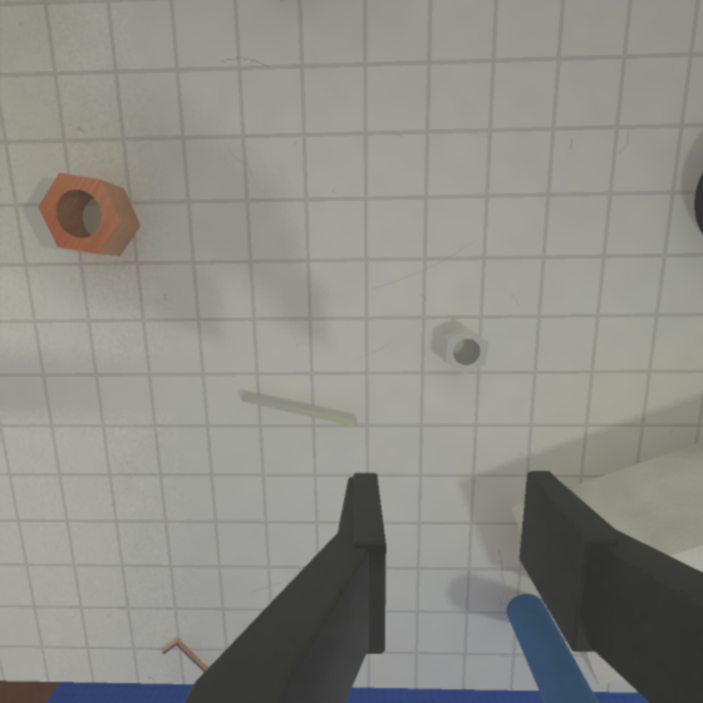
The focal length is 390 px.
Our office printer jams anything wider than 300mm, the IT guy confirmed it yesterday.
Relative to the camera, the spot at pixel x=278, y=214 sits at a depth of 189mm.
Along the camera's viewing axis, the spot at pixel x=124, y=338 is 203mm out.
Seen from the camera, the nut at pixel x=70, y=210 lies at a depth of 184mm.
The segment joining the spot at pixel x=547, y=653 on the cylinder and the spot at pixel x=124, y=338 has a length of 260mm.
